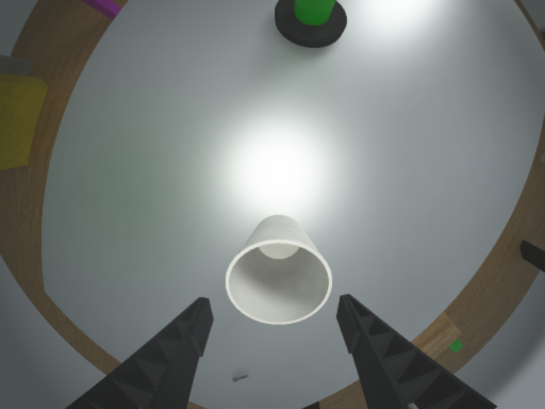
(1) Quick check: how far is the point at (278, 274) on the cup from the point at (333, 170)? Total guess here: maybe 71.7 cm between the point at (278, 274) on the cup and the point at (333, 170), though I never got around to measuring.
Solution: 14.1 cm
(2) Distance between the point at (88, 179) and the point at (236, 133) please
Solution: 26.5 cm
